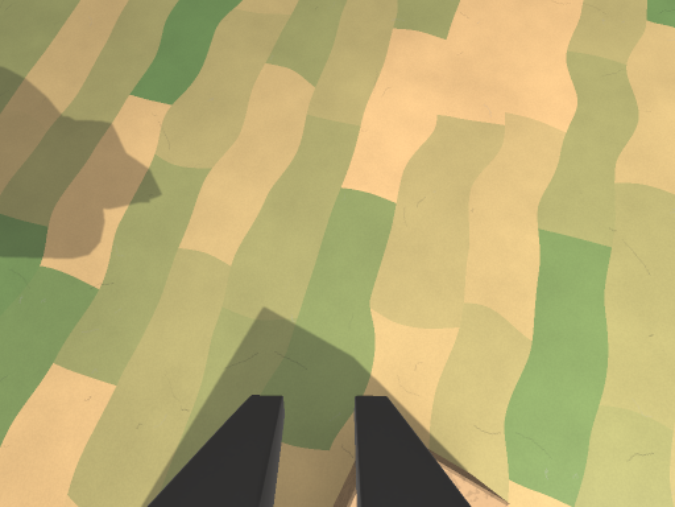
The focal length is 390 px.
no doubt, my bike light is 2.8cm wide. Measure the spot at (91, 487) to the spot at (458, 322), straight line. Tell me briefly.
15.6cm
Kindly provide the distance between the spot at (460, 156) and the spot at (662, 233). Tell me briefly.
Around 9.4cm, point to point.
